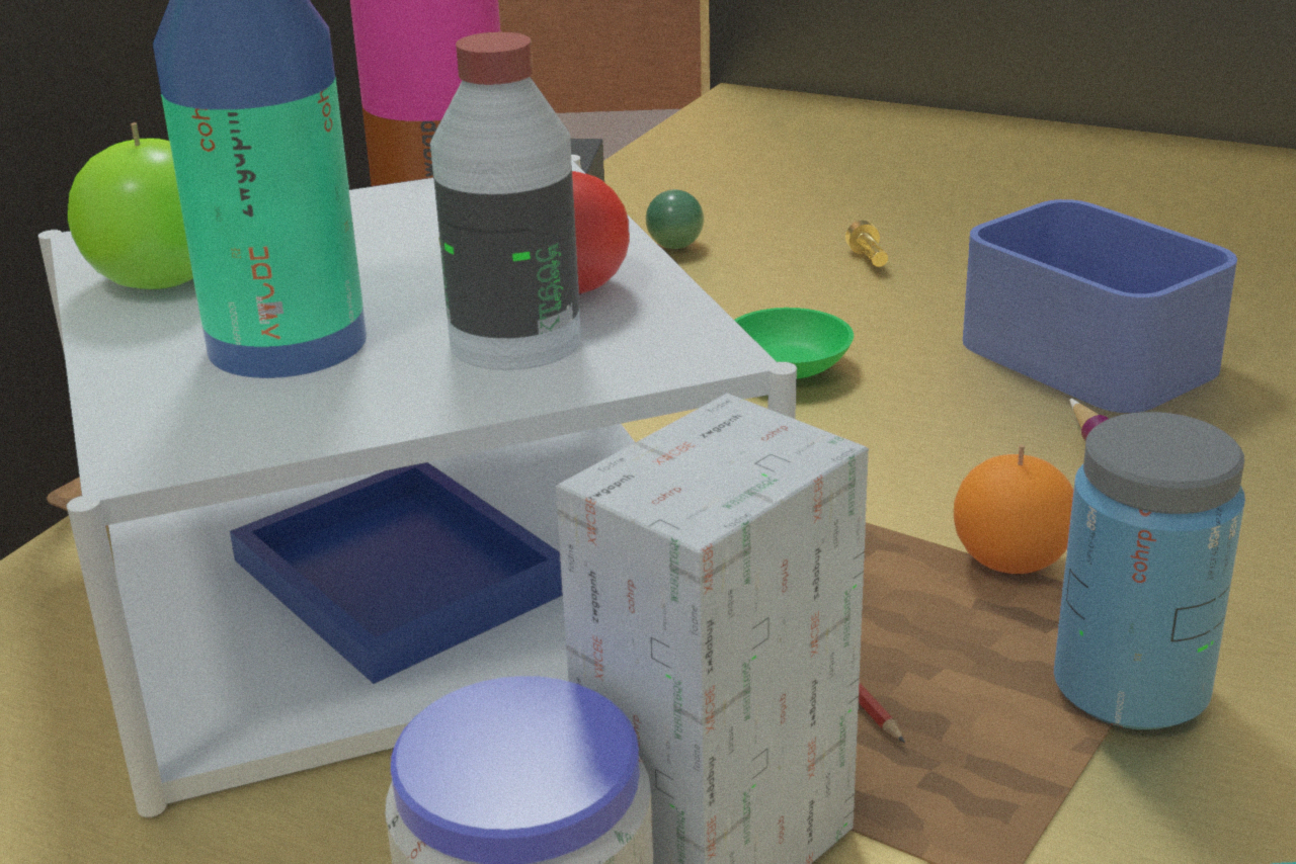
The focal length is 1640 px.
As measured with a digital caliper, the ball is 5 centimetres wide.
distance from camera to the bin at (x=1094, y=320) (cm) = 114
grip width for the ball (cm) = 5
